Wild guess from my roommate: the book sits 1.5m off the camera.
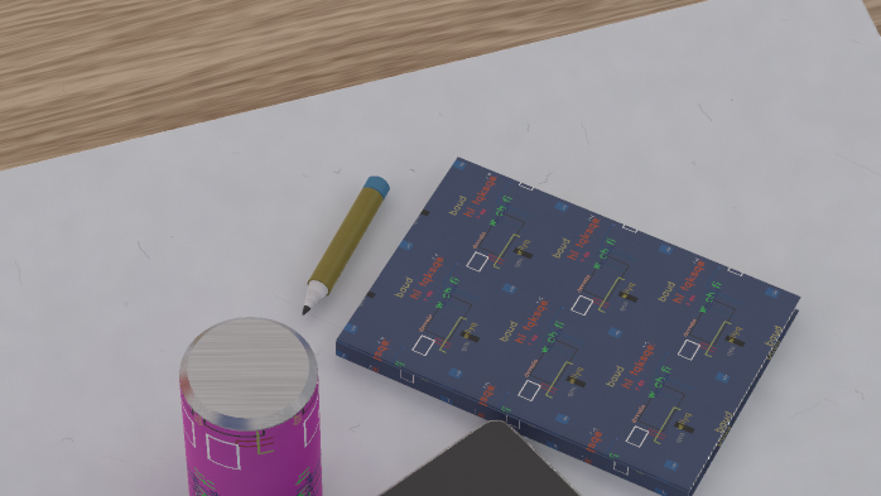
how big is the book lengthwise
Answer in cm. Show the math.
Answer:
Depth ≈ 192.0 cm
Edges: (395, 251), (745, 402)
Apparent size = √((745 - 395)² + (402 - 251)²) = 381 px
Focal length ≈ 3740 px
True size = depth × apparent size / focal length = 192.0 × 381 / 3740 = 19.6 cm
